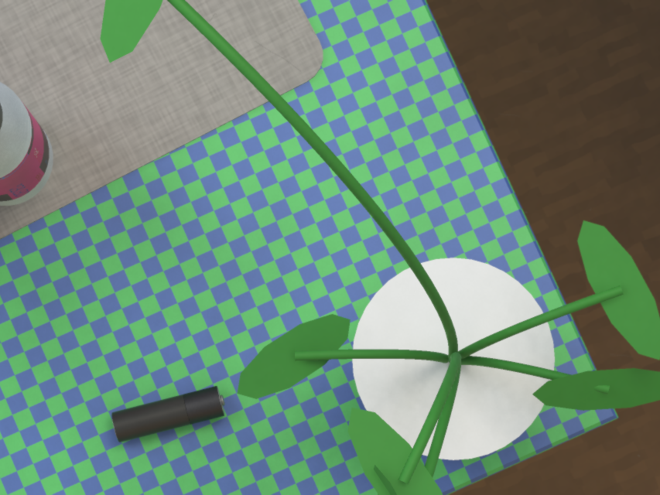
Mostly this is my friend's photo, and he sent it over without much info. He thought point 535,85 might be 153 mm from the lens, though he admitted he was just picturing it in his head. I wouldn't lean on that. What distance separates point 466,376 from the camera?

934 mm.

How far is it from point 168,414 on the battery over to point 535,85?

846 mm.

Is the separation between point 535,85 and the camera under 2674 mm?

Yep.

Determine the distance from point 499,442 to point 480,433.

9 mm.

